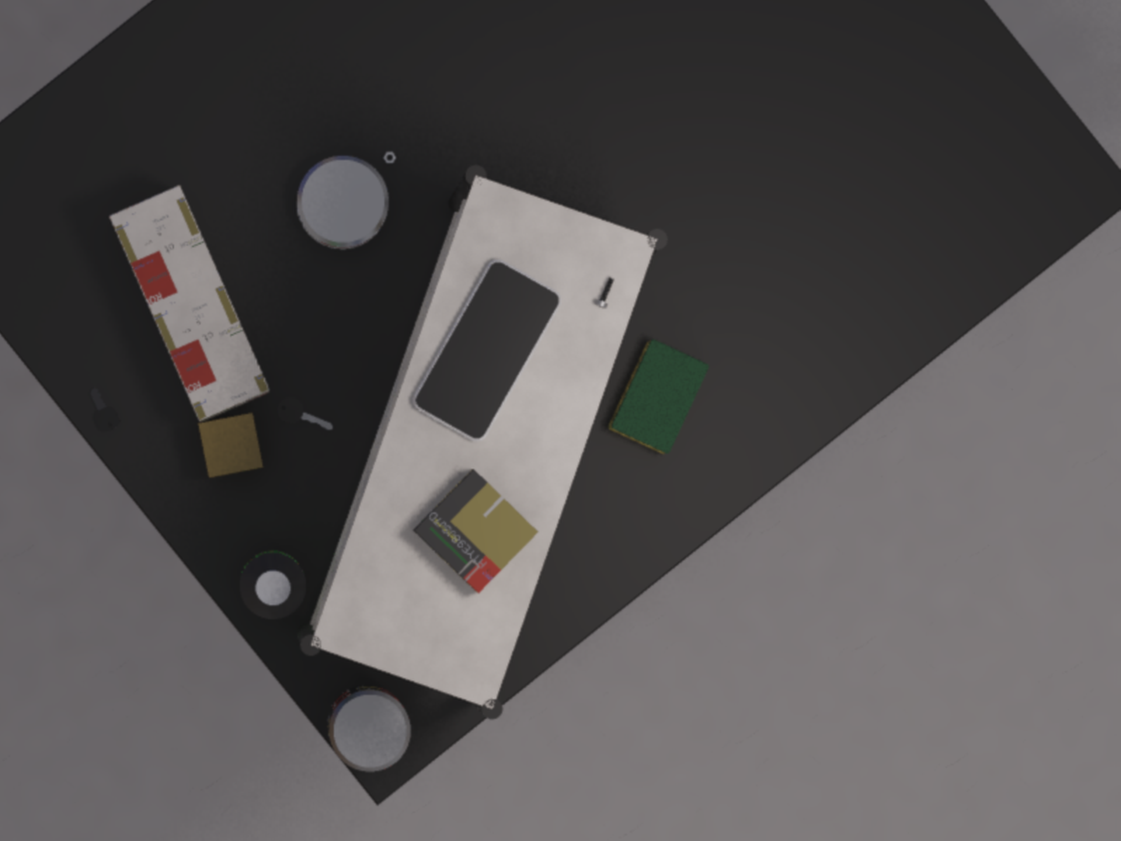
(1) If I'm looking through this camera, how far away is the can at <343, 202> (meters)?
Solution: 3.61m
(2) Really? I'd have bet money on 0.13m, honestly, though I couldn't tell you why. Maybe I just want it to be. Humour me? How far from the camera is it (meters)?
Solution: 3.61m
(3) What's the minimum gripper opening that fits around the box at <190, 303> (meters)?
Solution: 0.07m
